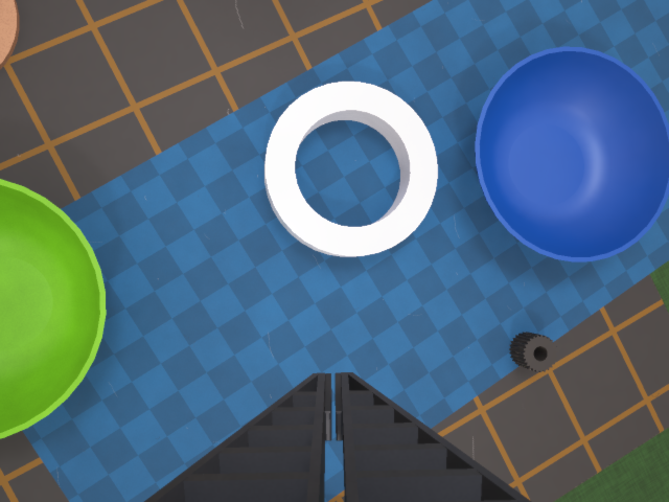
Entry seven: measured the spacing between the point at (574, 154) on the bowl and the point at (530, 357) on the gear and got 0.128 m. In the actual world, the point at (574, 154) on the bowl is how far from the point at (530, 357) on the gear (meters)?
Straight line: 0.128 m.
